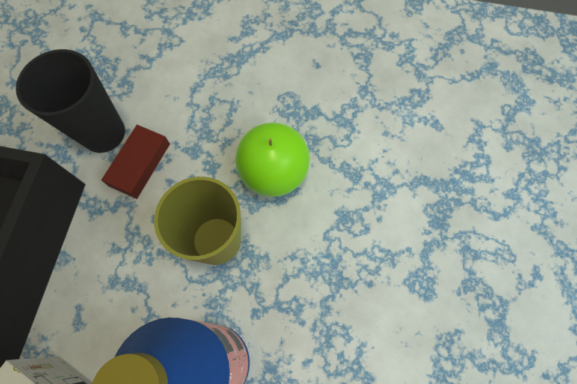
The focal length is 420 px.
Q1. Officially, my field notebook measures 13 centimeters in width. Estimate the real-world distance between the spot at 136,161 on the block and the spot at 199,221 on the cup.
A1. 9 centimeters

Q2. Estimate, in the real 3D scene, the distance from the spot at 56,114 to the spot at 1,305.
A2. 16 centimeters

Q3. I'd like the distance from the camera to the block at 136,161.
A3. 42 centimeters

